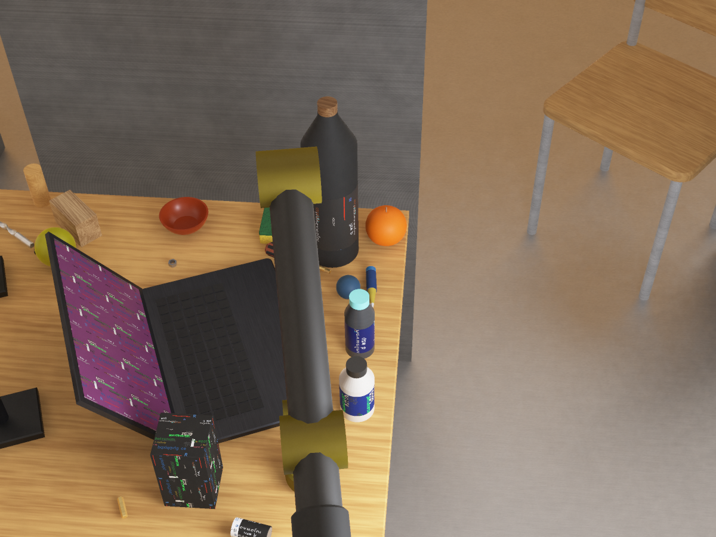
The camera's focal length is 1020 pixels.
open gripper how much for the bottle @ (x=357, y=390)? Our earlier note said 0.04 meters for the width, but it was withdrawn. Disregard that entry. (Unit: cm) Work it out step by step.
Depth ≈ 146.0 cm
Edges: (339, 389), (374, 389)
Size in the image = 374 − 339 = 35 px
Physical size = depth × size in the image / focal length = 146.0 × 35 / 1020 = 5.0 cm
